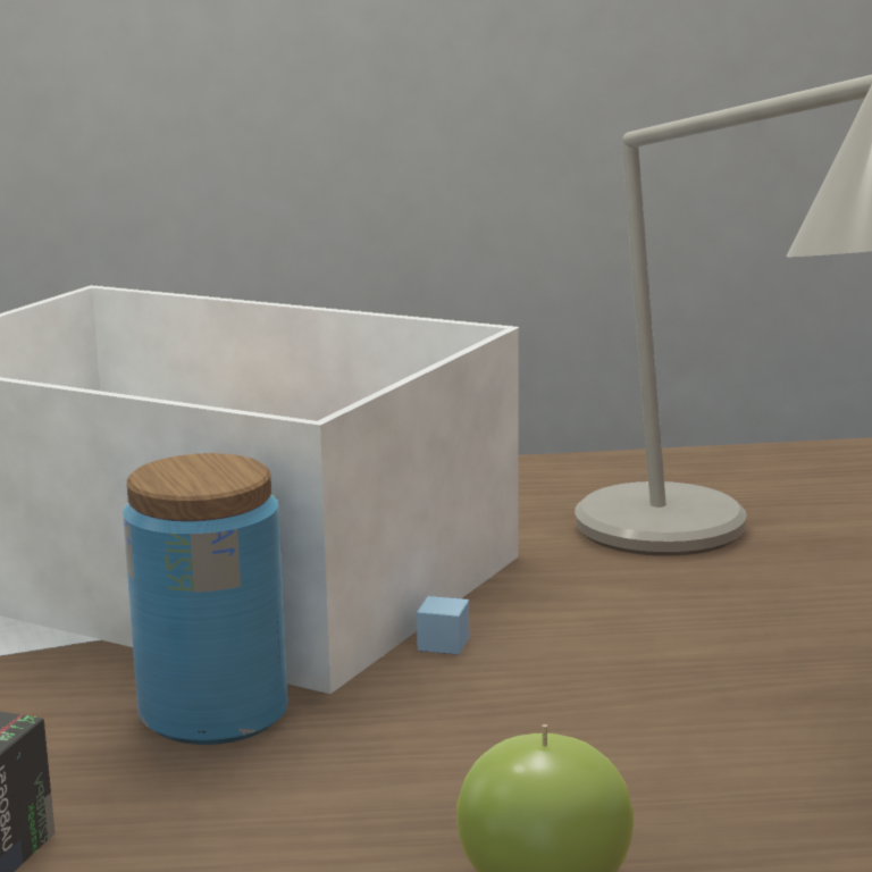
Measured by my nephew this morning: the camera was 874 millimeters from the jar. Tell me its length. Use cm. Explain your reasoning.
Distance from the camera = 87.4 cm (from the question)
Edges: (196, 454), (218, 743)
Size in the image = sqrt((218 - 196)**2 + (743 - 454)**2) = 290 px
Focal length ~ 1740 px
Physical size = distance from the camera * size in the image / focal length = 87.4 * 290 / 1740 = 14.6 cm
